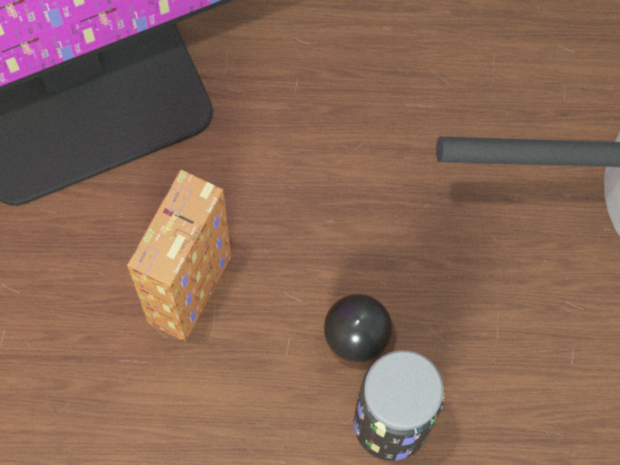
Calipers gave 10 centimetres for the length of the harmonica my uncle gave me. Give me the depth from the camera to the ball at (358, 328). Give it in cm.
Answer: Roughly 124.1 centimetres from the viewpoint.
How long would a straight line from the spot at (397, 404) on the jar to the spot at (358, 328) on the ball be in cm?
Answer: Around 12.7 centimetres.
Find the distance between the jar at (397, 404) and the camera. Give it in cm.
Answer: I'd say 112.9 centimetres.
